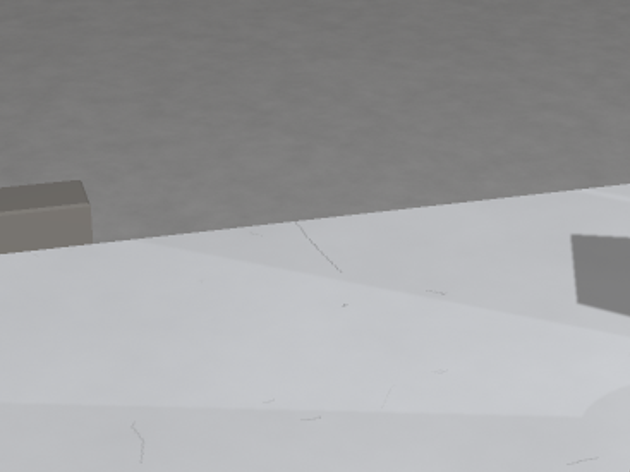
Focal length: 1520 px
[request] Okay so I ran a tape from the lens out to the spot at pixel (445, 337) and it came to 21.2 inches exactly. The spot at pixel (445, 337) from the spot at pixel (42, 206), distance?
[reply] approx. 52.3 inches
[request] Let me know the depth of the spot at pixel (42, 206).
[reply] approx. 71.3 inches
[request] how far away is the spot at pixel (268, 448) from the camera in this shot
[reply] approx. 18.7 inches
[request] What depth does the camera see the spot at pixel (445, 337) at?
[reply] 21.2 inches
